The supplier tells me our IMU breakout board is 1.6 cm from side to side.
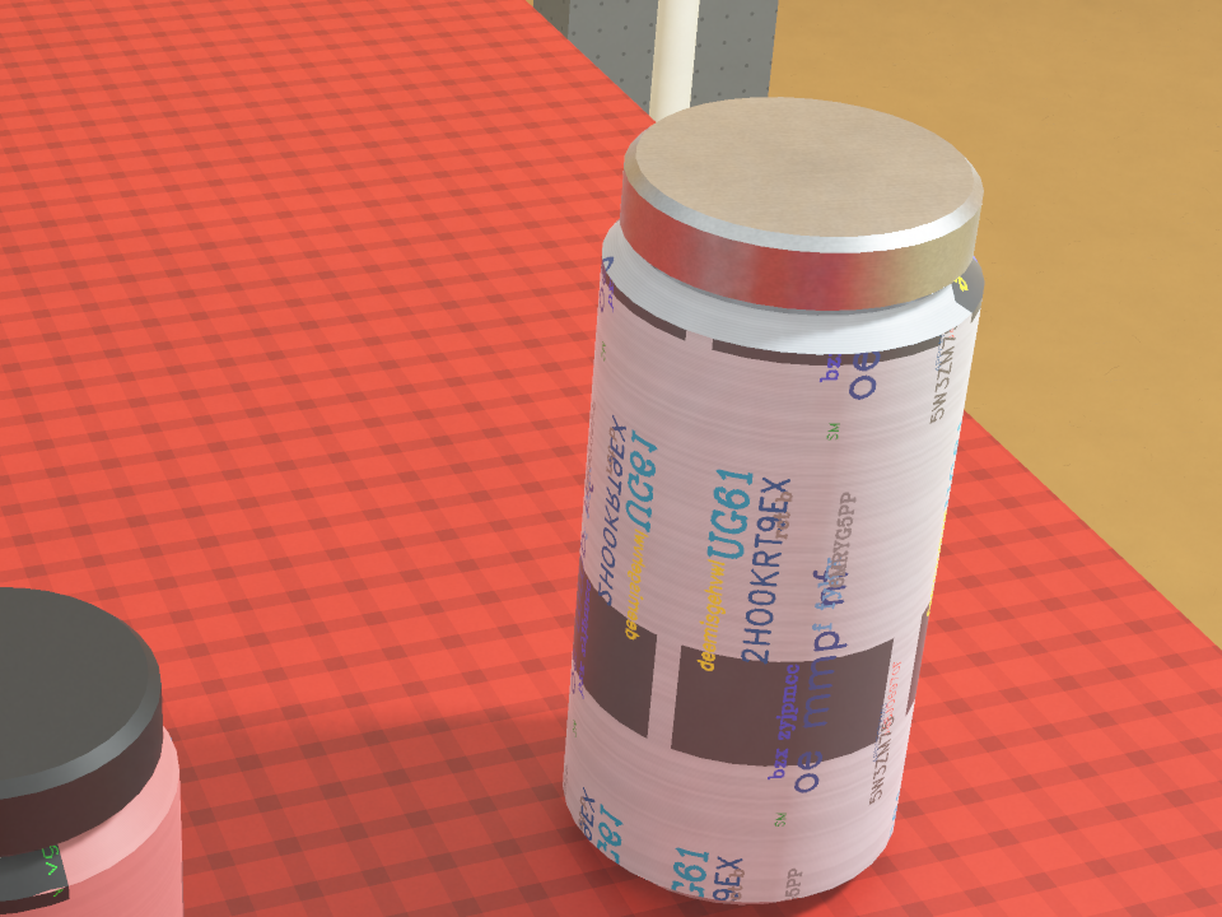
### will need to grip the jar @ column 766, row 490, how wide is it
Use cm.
In reality, the jar @ column 766, row 490 is 6.7 cm wide.

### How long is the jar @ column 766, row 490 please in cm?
The overall length of the jar @ column 766, row 490 works out to 15.7 cm.

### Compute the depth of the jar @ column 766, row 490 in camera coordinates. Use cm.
The camera depth at the jar @ column 766, row 490 is 42.8 cm.

